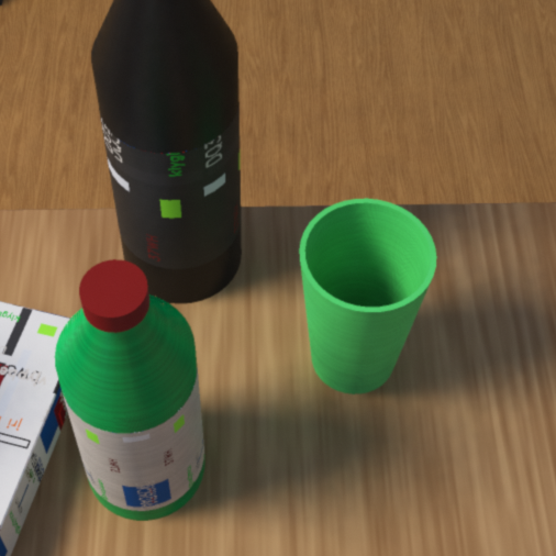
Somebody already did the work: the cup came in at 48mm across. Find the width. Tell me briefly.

48mm wide.

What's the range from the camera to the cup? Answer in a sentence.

The camera is 502mm from the cup.

